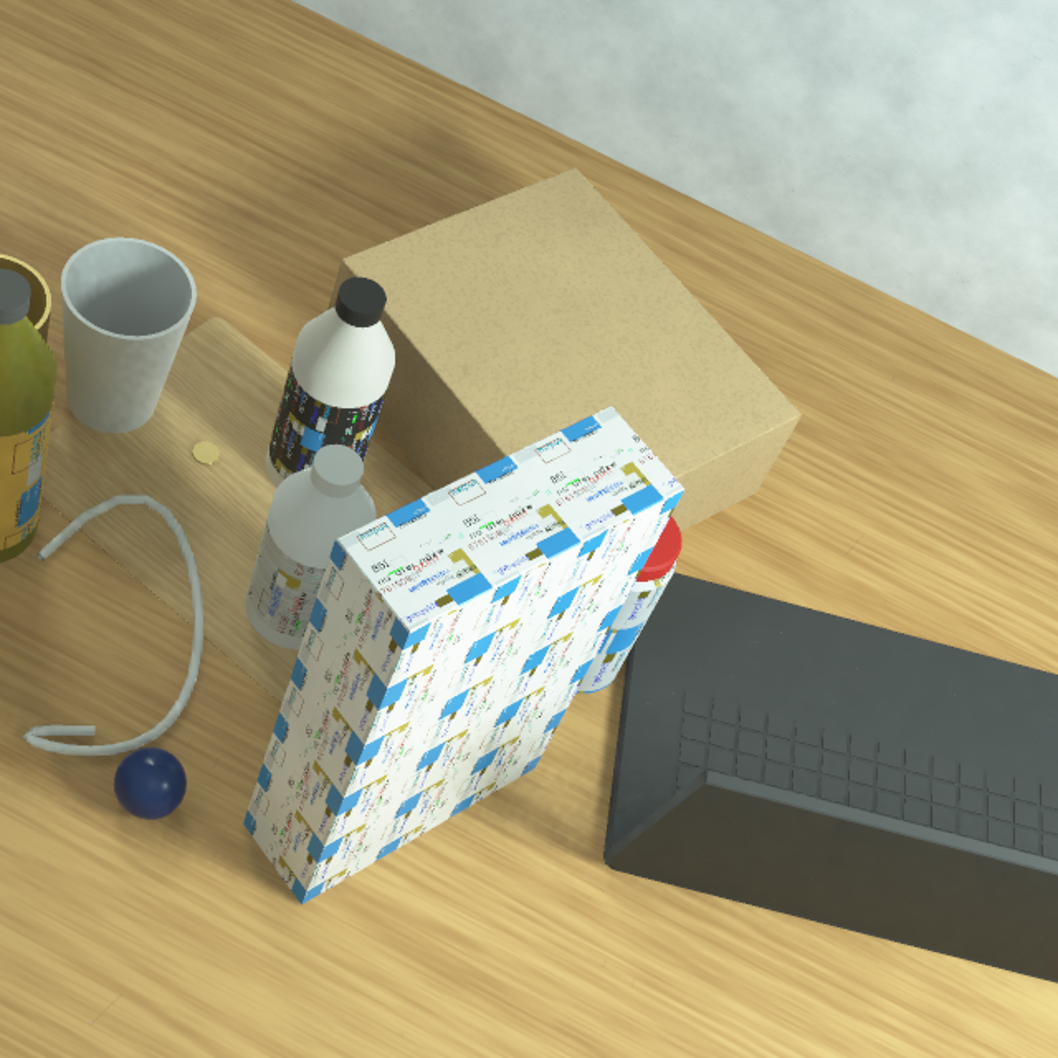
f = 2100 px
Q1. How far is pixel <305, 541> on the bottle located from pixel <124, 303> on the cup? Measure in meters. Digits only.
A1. 0.25

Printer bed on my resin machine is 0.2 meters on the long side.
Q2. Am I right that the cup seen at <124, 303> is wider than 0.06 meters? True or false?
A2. True.

